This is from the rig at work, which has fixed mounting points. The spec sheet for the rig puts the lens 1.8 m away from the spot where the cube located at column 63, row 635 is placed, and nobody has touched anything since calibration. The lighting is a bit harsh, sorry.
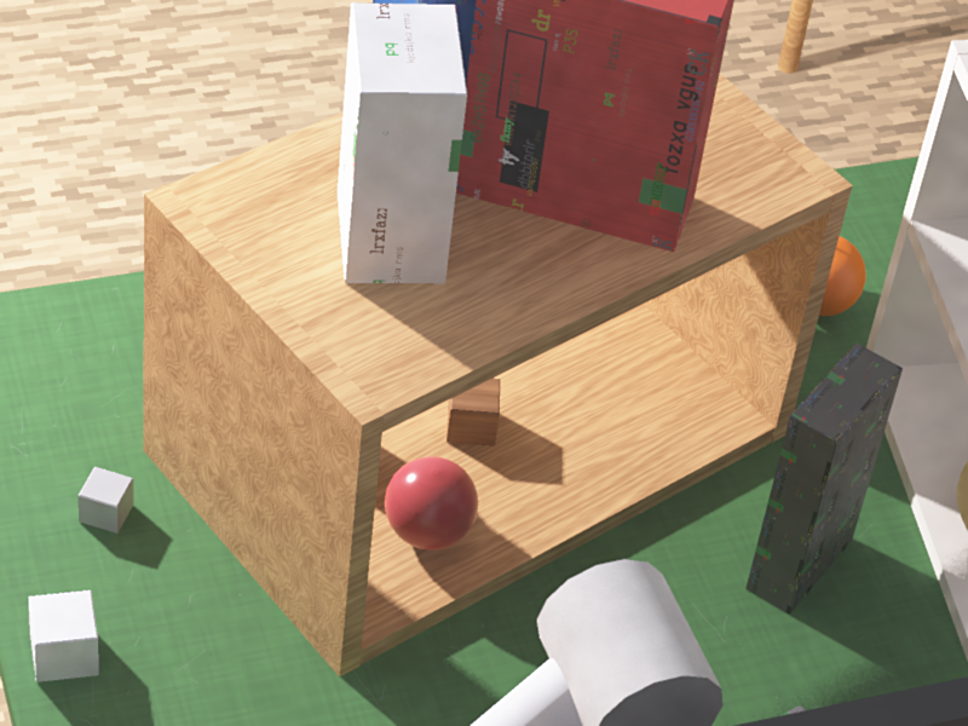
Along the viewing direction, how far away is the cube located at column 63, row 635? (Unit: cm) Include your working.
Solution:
Distance from the camera ≈ 180.0 cm, as given
No estimate is needed, so the answer is 180.0 cm.
